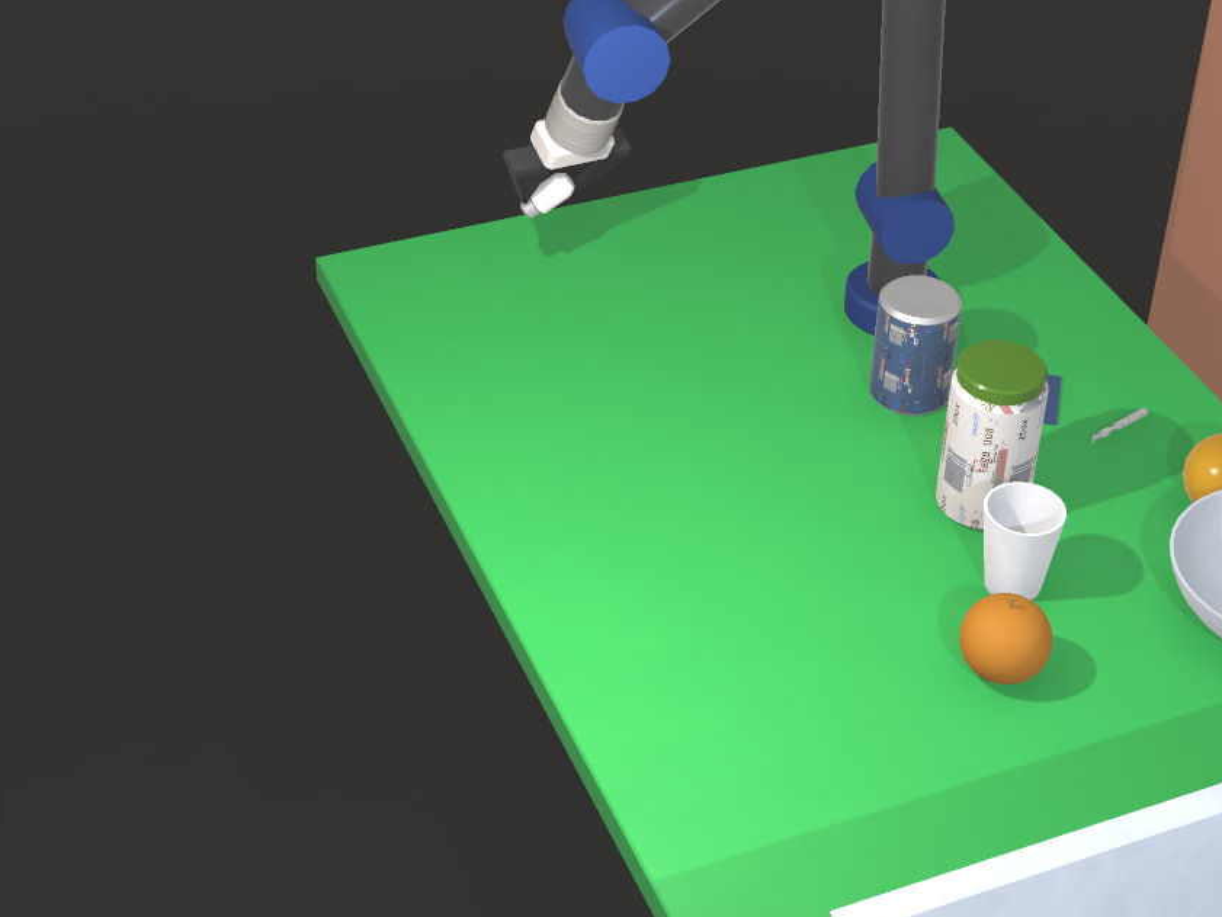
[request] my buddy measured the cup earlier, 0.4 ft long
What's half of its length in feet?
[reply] 0.2 ft.
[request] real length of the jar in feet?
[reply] 0.7 ft.
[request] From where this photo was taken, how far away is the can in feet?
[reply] 8.8 ft.
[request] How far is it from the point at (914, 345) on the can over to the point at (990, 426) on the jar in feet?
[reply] 0.7 ft.
